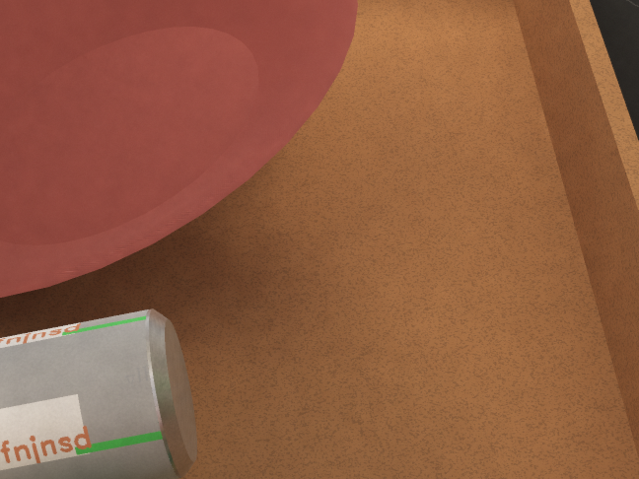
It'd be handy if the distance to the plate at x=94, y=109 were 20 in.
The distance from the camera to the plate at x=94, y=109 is 28.7 in.
